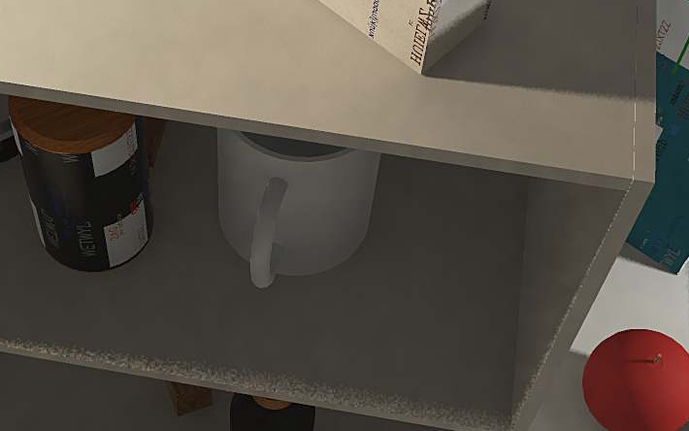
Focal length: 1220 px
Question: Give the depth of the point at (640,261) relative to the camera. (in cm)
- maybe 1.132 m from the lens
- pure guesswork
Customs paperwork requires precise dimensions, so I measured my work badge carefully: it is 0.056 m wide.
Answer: About 100.4 cm

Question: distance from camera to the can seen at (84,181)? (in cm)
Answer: About 60.3 cm

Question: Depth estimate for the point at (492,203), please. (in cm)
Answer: About 72.8 cm

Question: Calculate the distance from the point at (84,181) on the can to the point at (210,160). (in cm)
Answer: About 13.7 cm

